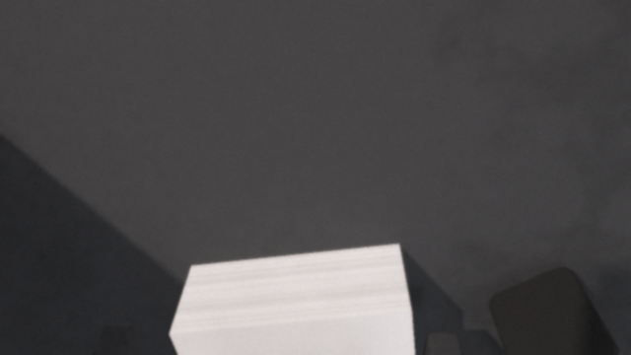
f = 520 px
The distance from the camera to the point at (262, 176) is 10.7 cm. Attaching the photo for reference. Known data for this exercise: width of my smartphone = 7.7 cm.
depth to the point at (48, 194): 11 cm
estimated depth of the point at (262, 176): 10.7 cm
